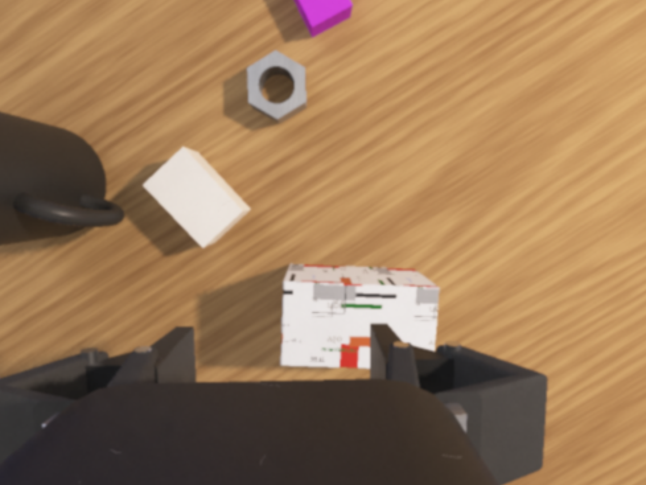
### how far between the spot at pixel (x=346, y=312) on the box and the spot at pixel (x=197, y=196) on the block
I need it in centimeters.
12.3 centimeters

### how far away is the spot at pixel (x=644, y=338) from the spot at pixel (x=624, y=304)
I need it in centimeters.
3.4 centimeters

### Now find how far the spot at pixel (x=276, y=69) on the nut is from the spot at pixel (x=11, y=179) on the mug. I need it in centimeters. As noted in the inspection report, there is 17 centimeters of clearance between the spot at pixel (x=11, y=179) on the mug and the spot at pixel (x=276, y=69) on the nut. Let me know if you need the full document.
17 centimeters

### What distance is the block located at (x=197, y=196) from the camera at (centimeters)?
27.8 centimeters

